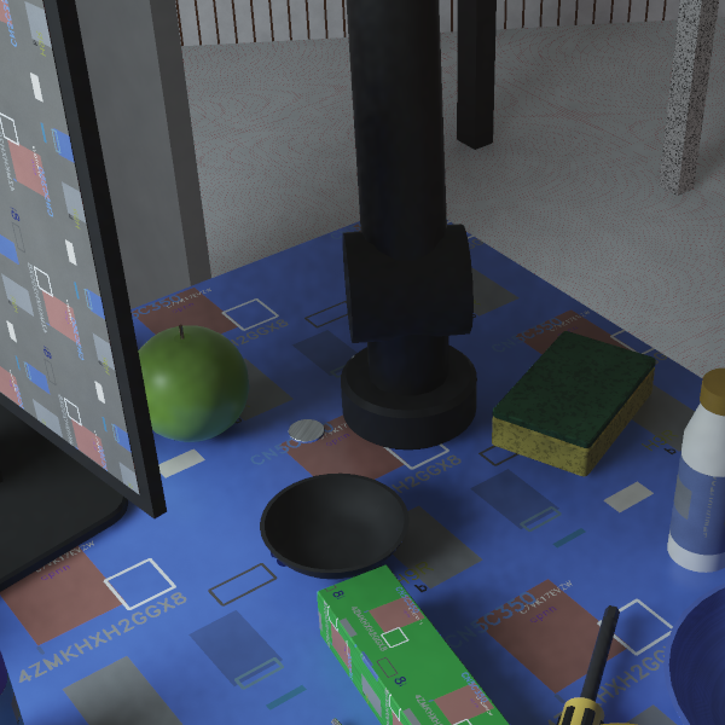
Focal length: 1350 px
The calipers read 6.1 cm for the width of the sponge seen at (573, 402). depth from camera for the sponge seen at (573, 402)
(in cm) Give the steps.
Physical size = 6.1 cm (as stated)
Edge pixels: (531, 368), (618, 435)
Size in the image = sqrt((618 - 531)**2 + (435 - 368)**2) = 110 px
Depth = focal length * physical size / size in the image = 1350 * 6.1 / 110 = 74.9 cm
